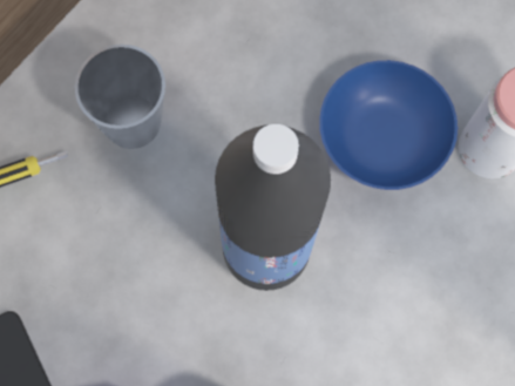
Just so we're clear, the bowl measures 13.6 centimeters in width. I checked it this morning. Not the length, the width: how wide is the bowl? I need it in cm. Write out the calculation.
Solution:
Physical span = 13.6 cm (your figure)
No estimate is needed, so the answer is 13.6 cm.
